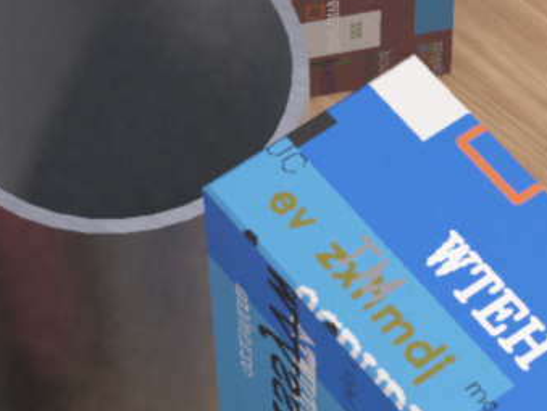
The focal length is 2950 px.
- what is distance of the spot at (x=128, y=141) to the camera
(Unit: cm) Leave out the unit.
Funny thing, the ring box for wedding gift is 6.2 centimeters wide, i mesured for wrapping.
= 62.8
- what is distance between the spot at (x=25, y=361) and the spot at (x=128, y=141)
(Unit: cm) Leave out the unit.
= 6.6
